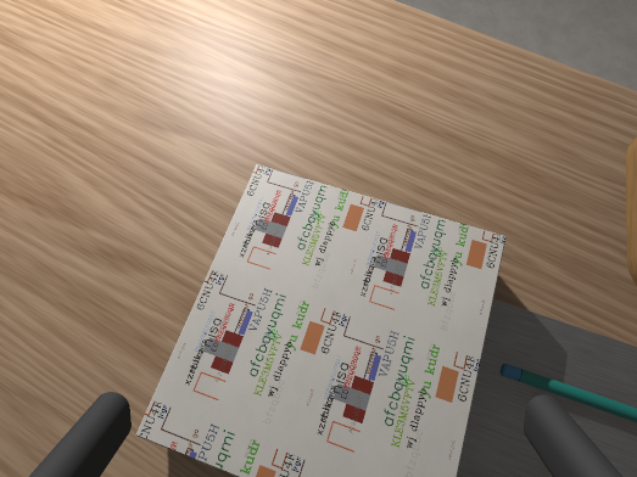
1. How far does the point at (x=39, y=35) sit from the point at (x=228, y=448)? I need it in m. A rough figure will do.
0.49 m
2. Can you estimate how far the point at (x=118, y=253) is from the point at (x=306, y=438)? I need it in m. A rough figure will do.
0.24 m
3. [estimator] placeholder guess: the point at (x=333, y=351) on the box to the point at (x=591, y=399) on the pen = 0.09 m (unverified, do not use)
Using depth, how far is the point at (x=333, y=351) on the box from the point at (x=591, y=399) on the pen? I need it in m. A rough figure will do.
0.2 m
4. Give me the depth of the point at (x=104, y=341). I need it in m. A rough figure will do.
0.37 m
